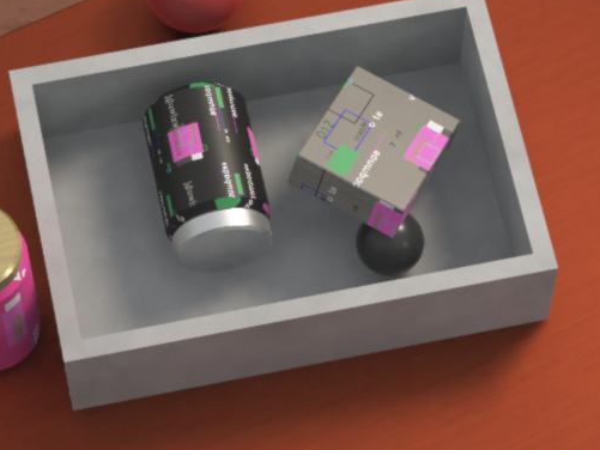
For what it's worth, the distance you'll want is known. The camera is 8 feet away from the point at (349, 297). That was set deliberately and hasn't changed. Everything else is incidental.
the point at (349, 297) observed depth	8 feet
